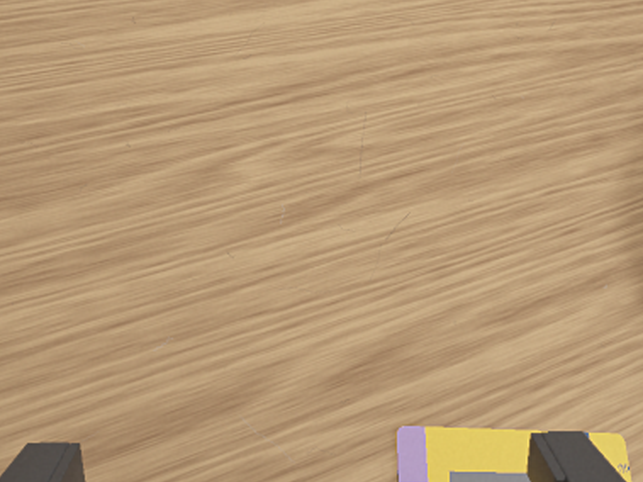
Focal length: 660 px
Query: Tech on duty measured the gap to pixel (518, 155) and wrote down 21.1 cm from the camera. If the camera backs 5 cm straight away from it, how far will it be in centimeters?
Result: 26.1 cm
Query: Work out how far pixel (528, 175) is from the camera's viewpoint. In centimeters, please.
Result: 20.9 cm
